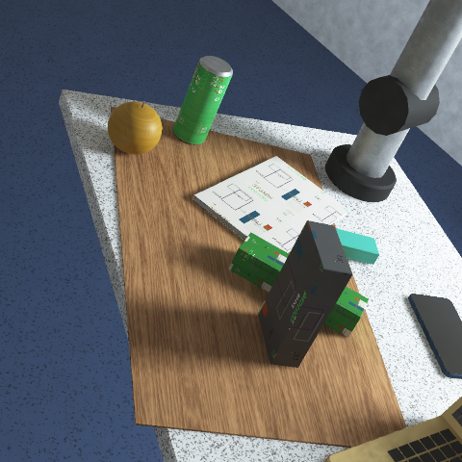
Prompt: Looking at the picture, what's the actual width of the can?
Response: 5 centimeters.

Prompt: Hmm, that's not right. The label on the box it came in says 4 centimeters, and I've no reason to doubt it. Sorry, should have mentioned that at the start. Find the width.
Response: 4 centimeters.

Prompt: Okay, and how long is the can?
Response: 11 centimeters.

